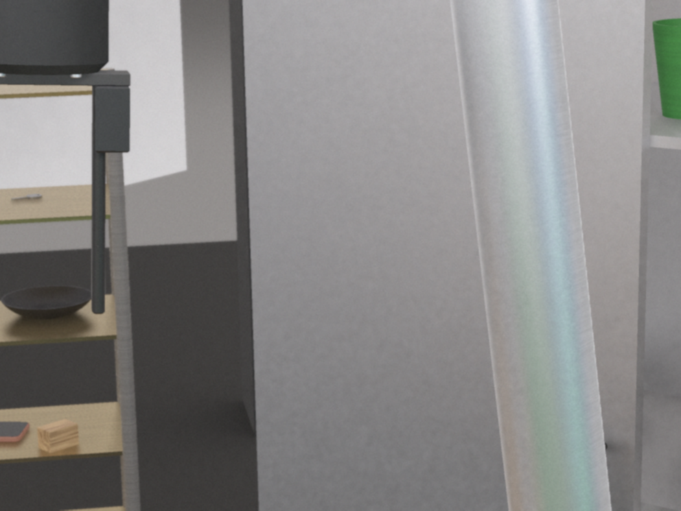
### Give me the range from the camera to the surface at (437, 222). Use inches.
It's 59 inches away.

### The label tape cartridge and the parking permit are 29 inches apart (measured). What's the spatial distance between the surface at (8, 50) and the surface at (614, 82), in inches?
Around 27.7 inches, point to point.

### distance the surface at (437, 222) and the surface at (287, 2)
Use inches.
9.7 inches

